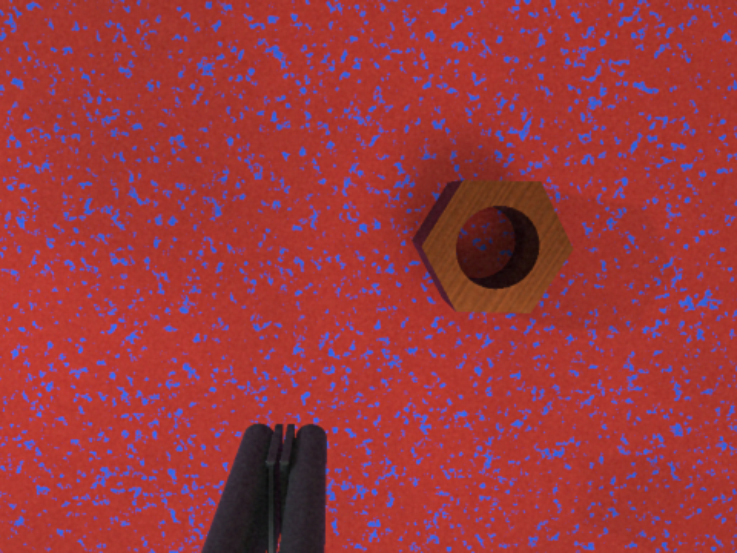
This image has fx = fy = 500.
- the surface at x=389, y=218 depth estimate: 16.5 centimetres
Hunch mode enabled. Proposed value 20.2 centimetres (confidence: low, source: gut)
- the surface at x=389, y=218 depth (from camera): 16.5 centimetres
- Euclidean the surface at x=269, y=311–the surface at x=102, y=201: 6.5 centimetres
